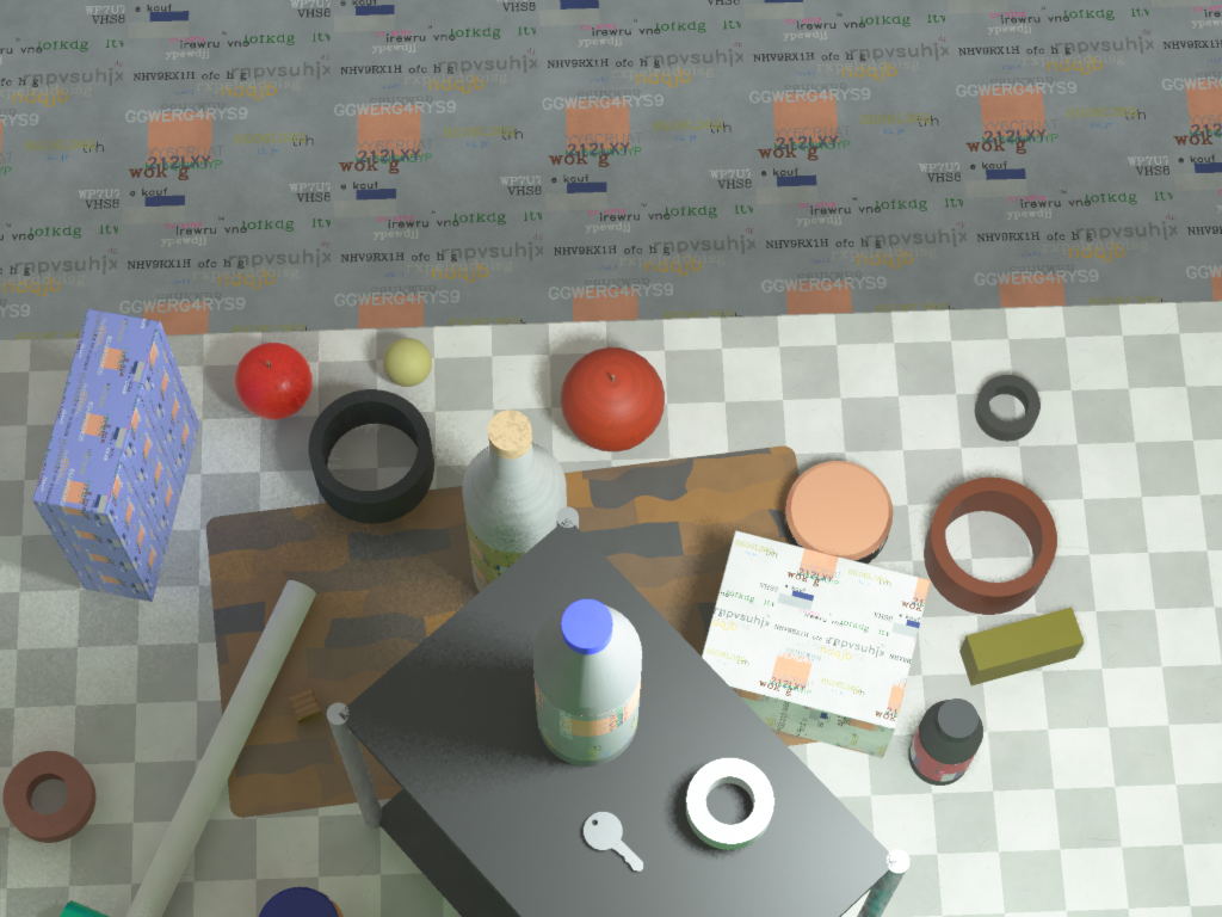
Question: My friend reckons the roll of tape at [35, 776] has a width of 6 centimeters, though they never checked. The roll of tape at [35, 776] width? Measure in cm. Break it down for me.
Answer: Depth ≈ 197.8 cm
Endpoints: (17, 828), (82, 764)
Size in the image = √((82 − 17)² + (828 − 764)²) = 91 px
Focal length ≈ 2590 px
True size = depth × size in the image ÷ focal length = 197.8 × 91 ÷ 2590 = 6.9 cm
